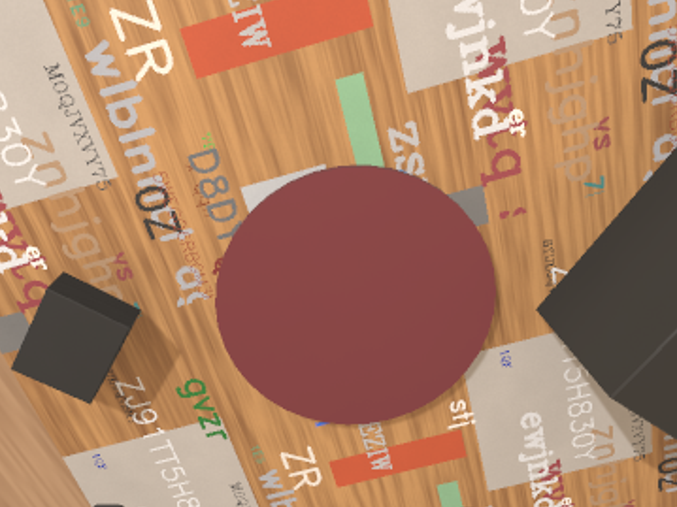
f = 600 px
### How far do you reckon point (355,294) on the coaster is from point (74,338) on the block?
98 mm

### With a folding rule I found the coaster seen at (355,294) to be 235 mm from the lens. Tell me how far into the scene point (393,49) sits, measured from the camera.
211 mm

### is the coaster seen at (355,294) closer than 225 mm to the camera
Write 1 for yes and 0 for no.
0

